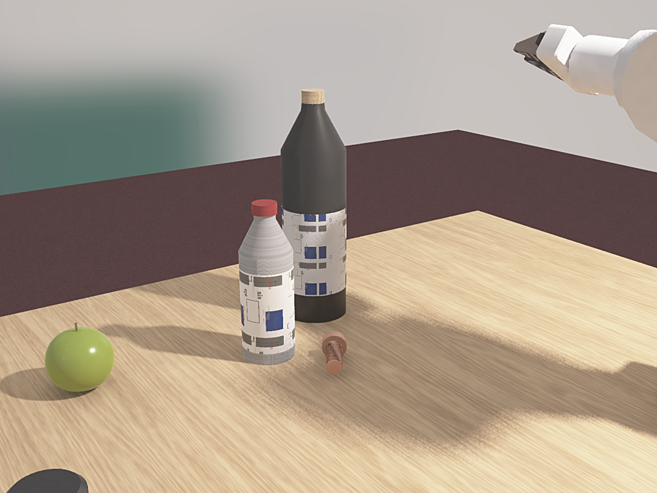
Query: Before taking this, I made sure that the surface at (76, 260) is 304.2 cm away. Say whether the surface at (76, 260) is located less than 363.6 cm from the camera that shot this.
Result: Yes.
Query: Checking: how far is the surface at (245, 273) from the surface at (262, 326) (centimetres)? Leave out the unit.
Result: 5.5
